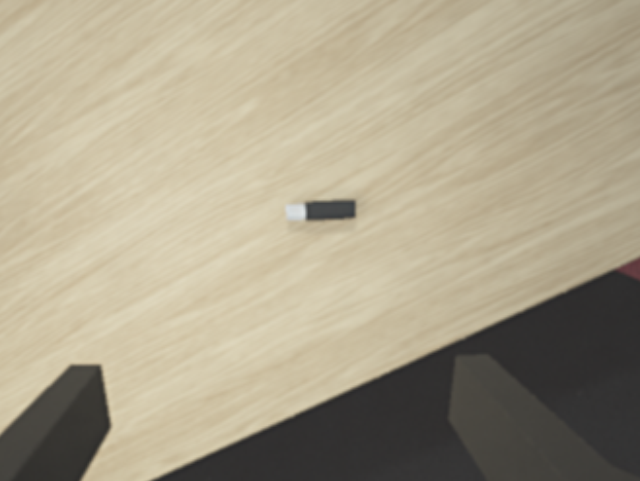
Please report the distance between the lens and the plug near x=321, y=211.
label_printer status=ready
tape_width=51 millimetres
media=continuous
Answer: 326 millimetres.
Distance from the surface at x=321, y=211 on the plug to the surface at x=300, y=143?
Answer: 56 millimetres.
